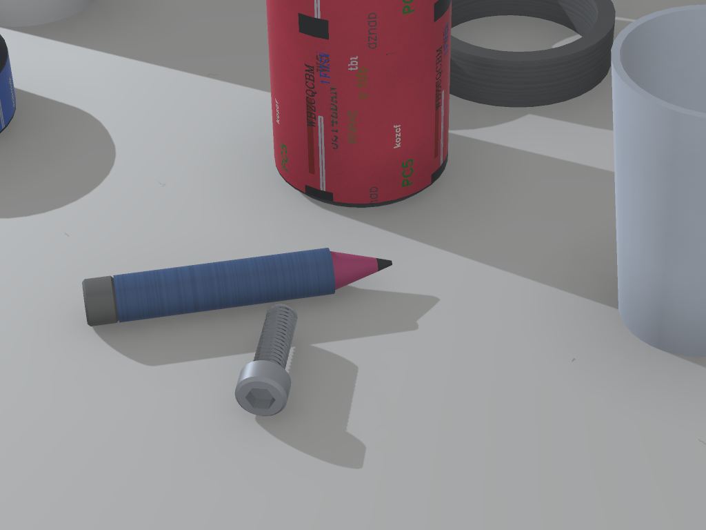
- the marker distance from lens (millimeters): 620
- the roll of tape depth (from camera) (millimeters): 730
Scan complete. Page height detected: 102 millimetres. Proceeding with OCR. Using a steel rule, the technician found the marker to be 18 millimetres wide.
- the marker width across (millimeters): 18
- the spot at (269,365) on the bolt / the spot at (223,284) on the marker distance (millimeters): 55
